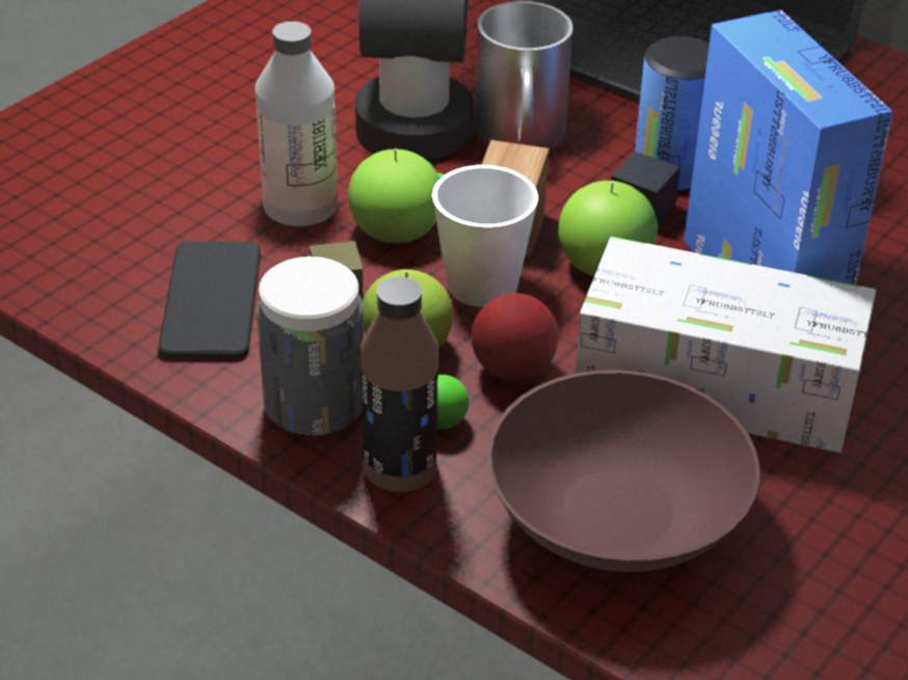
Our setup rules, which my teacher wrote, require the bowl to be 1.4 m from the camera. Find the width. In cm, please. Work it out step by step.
Distance ≈ 121.8 cm
Edges: (488, 471), (758, 471)
Size in pixels = 758 - 488 = 270 px
Focal length ≈ 1760 px
Physical size = distance · size in pixels / focal length = 121.8 · 270 / 1760 = 18.7 cm
